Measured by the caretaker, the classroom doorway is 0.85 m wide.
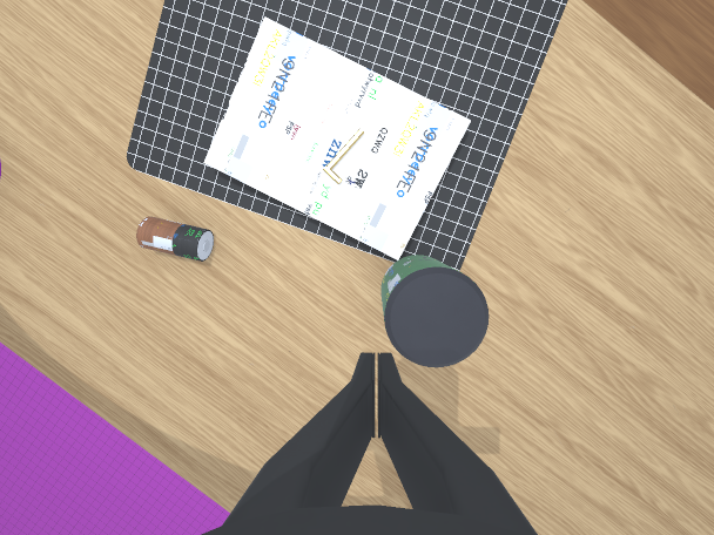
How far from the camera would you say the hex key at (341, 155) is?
Roughly 0.296 m from the viewpoint.
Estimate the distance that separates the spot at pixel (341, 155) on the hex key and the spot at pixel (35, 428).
Somewhere around 1.77 m.
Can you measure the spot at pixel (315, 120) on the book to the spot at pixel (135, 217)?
It comes to 0.218 m.
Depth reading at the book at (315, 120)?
0.299 m or so.
